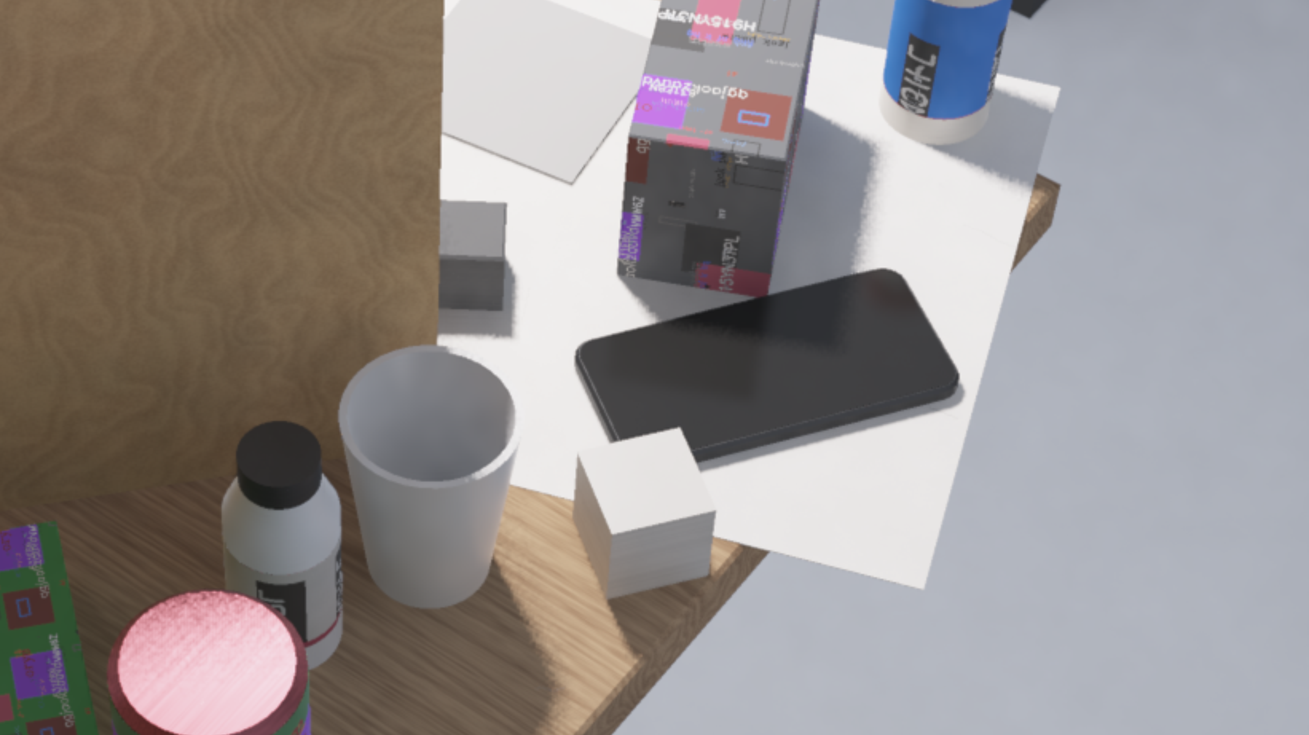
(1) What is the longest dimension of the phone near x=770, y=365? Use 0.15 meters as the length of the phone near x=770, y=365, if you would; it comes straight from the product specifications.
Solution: 0.15 meters
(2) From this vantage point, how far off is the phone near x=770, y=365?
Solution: approximately 1.34 meters
